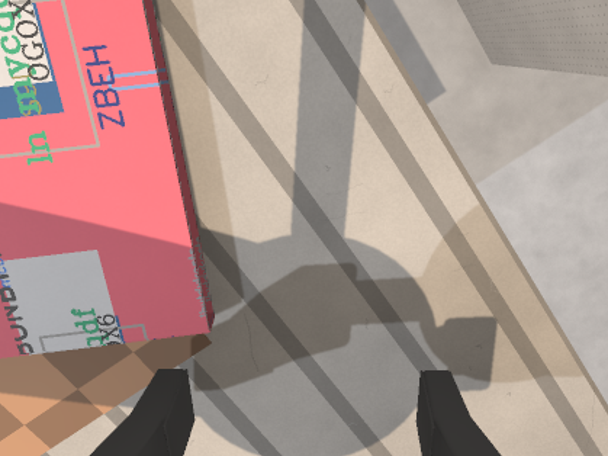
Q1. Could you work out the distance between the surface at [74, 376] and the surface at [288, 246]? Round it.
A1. About 8 cm

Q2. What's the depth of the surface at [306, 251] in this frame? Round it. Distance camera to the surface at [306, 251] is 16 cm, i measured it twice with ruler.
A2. 16 cm

